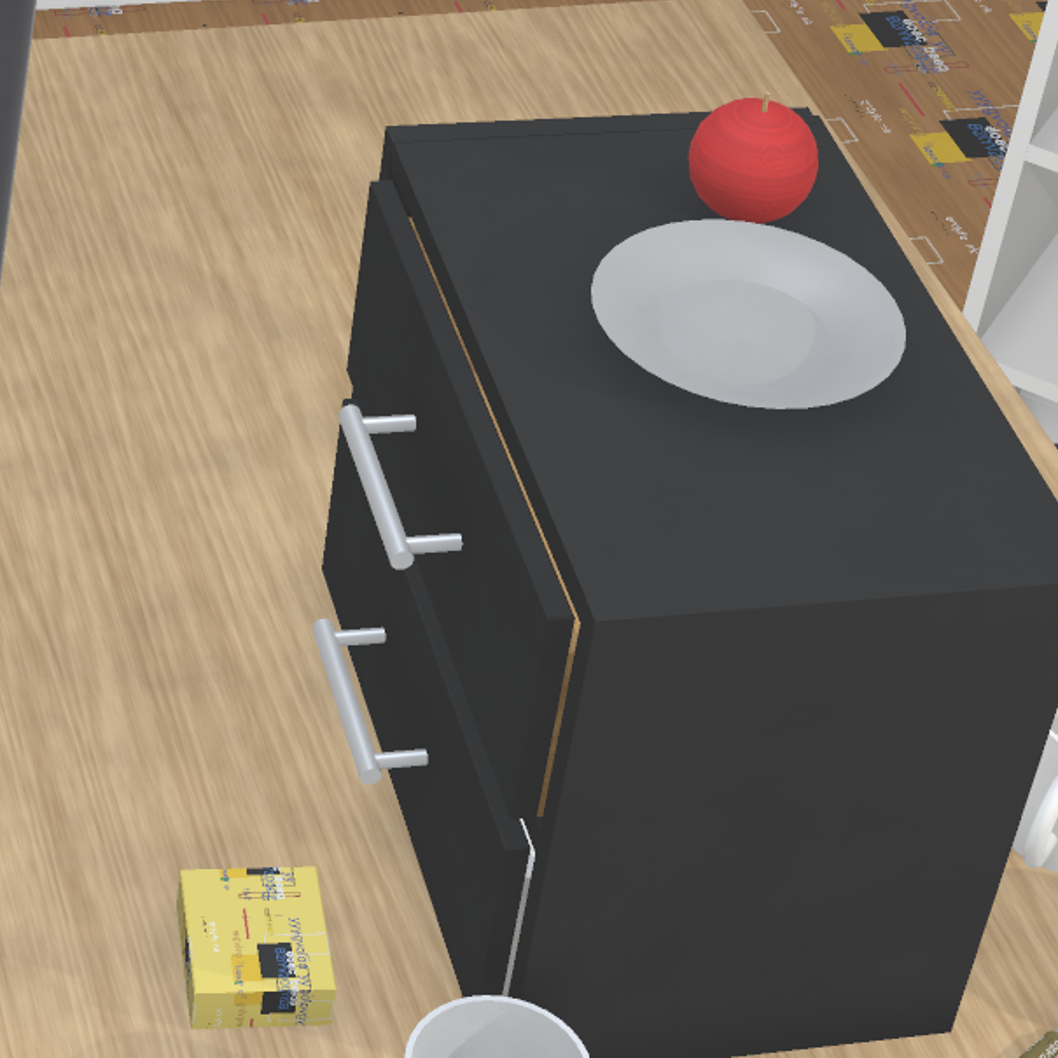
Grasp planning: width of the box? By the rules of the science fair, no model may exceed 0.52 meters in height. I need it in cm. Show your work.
Distance from the camera ≈ 148.7 cm
Edges: (182, 949), (327, 945)
Size in the image = √((327 − 182)² + (949 − 945)²) = 145 px
Focal length ≈ 3110 px
Real size = distance from the camera × size in the image / focal length = 148.7 × 145 / 3110 = 6.9 cm
